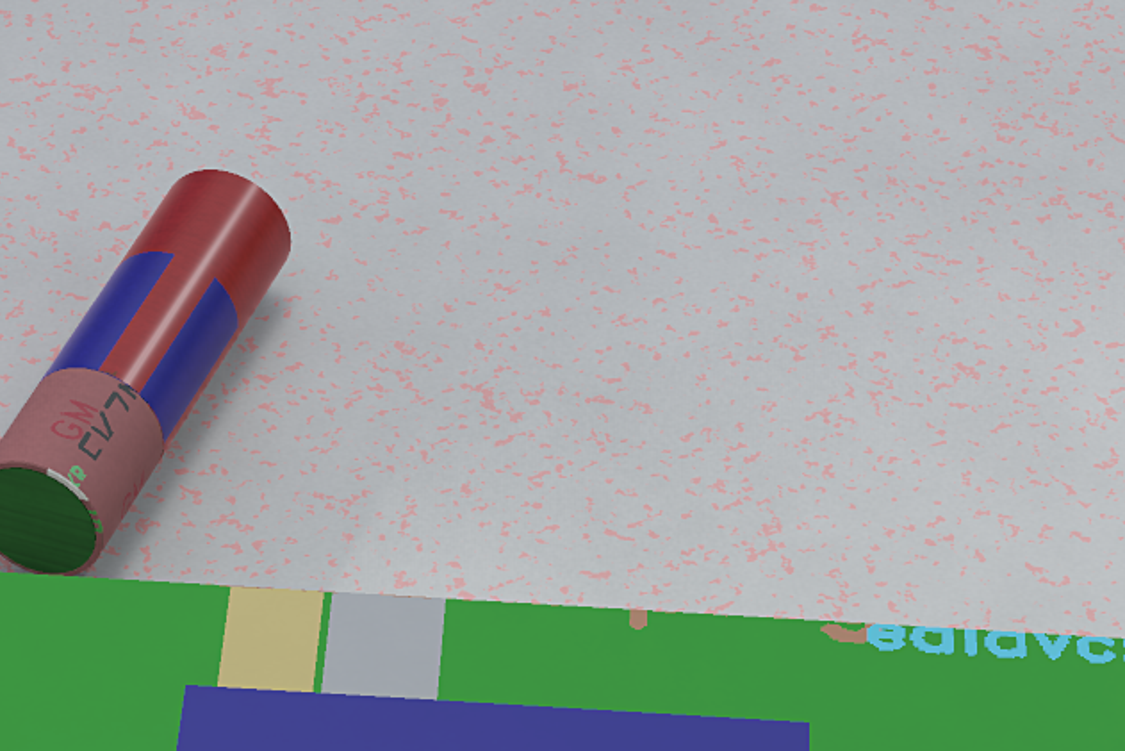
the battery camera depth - 61.2 centimetres
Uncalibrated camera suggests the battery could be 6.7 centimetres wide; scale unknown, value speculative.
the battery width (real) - 1.8 centimetres
